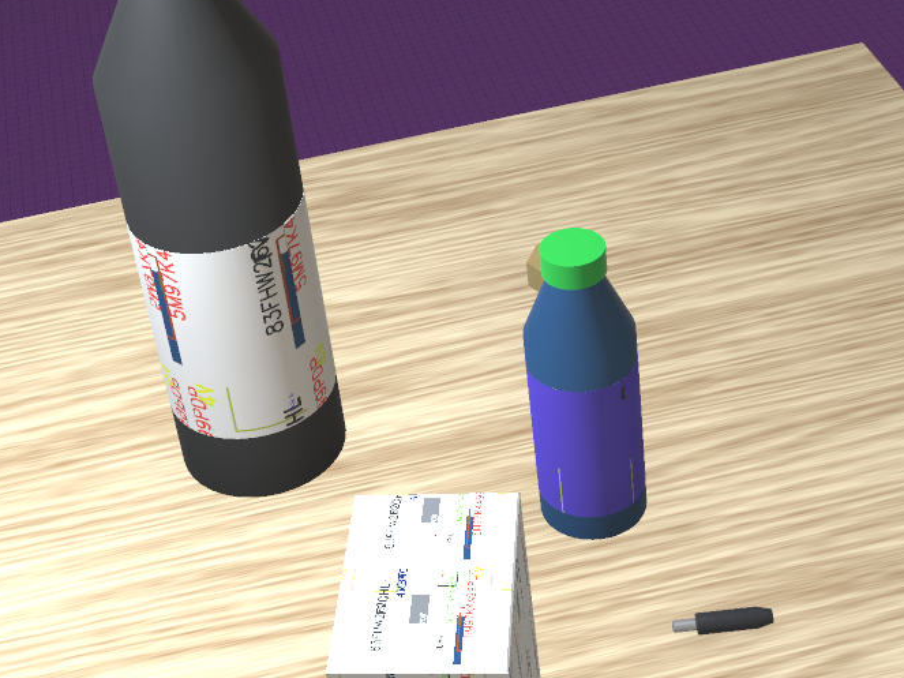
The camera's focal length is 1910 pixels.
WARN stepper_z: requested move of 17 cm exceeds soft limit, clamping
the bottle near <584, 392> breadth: 5 cm
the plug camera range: 86 cm
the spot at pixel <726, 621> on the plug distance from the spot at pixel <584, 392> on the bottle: 12 cm
